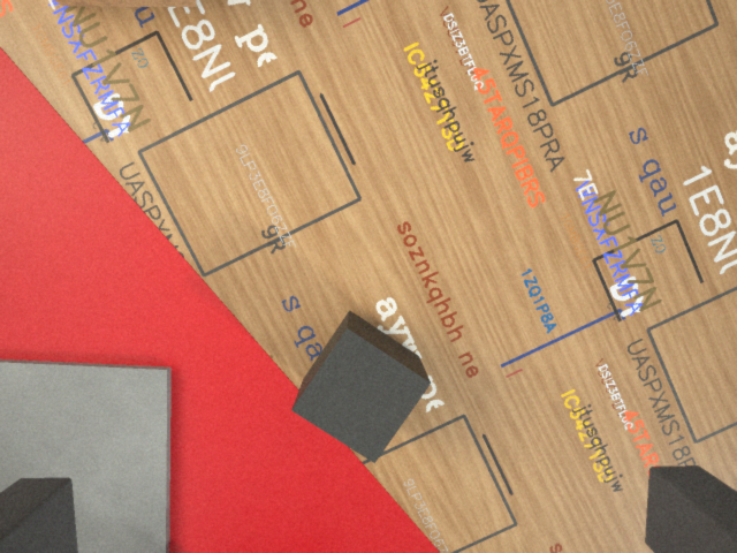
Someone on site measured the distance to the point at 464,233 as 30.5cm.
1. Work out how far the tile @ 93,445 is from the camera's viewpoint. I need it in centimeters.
Roughly 30.9cm.
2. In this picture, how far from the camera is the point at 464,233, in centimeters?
30.5cm.
